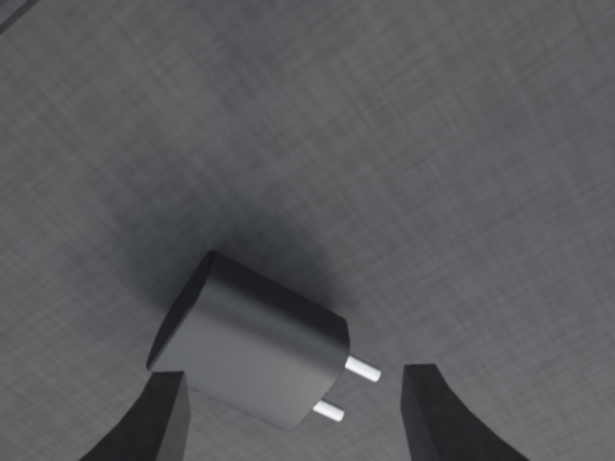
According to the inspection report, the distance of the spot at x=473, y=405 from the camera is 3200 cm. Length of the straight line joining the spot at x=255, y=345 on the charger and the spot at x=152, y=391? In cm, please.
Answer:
Straight line: 3.7 cm.
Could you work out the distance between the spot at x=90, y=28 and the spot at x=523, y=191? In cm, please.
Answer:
They're about 11.9 cm apart.
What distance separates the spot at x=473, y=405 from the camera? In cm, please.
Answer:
3200 cm can't be right. It looks like about 18.8 cm.
